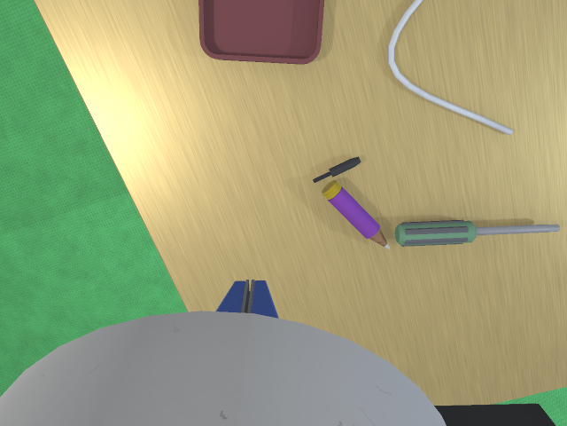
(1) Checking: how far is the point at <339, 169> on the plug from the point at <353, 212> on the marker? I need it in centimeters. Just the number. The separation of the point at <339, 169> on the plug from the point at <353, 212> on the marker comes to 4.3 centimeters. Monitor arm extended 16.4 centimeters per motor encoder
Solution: 4.3
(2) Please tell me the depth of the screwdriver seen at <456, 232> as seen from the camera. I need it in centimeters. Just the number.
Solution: 35
